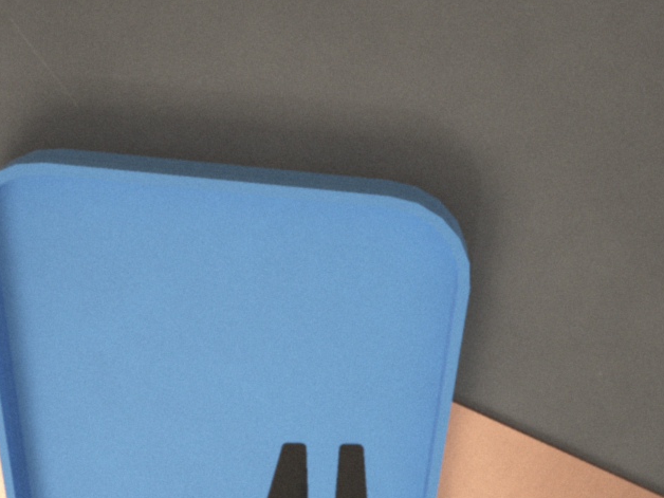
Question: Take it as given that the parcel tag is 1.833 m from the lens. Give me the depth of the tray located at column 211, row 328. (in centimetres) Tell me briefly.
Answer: 26.8 centimetres.

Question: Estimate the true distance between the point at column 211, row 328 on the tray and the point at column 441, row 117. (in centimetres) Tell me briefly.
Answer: 10.7 centimetres

